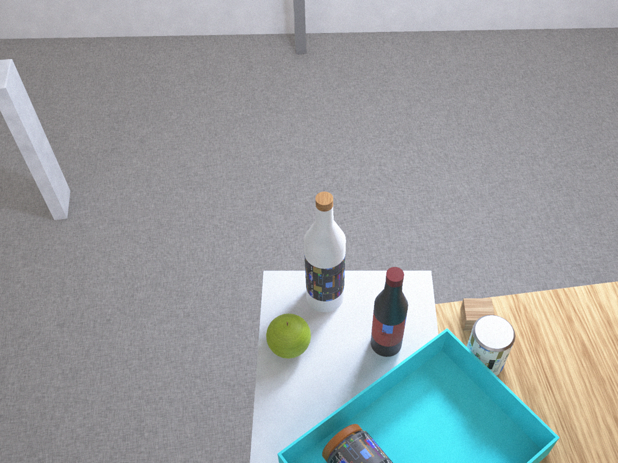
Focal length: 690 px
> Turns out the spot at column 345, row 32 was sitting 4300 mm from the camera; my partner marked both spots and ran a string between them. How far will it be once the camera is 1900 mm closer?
2400 mm
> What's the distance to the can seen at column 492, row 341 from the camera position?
1527 mm
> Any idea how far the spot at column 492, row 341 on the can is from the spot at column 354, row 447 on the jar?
388 mm
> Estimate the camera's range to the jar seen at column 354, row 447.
1413 mm
